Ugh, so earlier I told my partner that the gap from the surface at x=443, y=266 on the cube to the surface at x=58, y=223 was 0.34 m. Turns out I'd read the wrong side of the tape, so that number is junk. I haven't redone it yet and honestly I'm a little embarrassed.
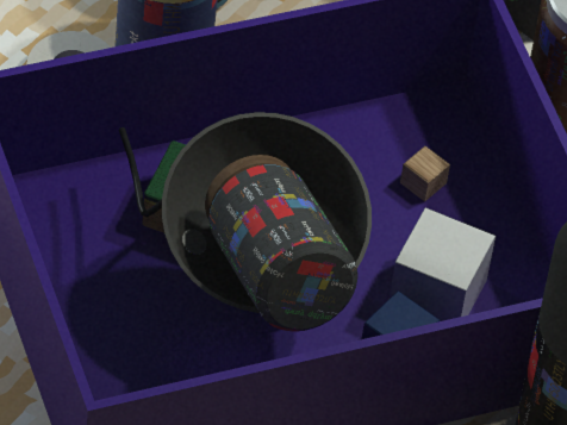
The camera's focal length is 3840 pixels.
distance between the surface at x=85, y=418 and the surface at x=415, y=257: 0.3 m.
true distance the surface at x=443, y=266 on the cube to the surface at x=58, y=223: 0.29 m.
